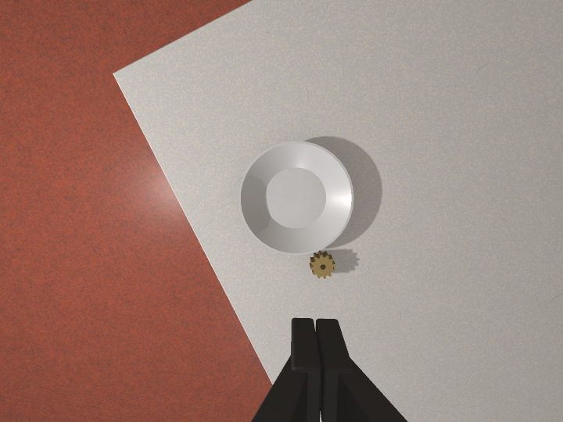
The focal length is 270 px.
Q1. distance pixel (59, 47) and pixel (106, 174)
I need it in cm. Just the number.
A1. 58.1

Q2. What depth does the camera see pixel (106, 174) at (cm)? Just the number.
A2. 127.6

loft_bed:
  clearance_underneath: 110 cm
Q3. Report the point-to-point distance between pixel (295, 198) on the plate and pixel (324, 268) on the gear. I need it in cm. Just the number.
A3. 10.6

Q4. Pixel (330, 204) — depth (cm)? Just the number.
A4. 37

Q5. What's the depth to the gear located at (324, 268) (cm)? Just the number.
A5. 37.5

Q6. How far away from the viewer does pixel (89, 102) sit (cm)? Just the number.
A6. 122.5

